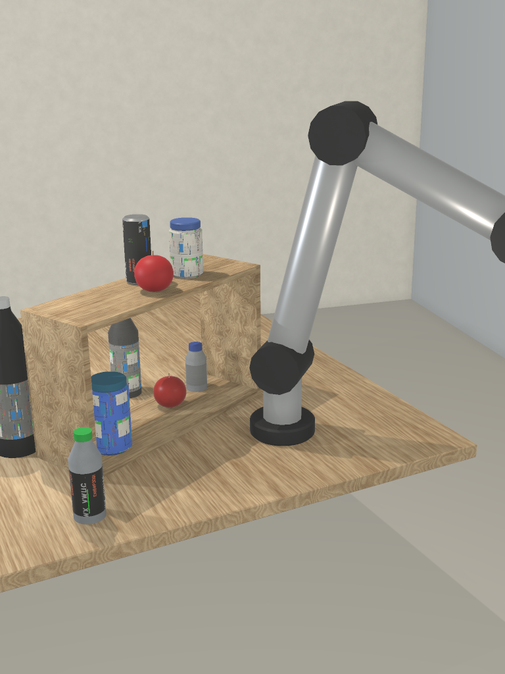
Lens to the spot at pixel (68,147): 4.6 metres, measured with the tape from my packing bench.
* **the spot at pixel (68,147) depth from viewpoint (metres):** 4.6
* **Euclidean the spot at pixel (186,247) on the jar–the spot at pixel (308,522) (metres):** 1.62
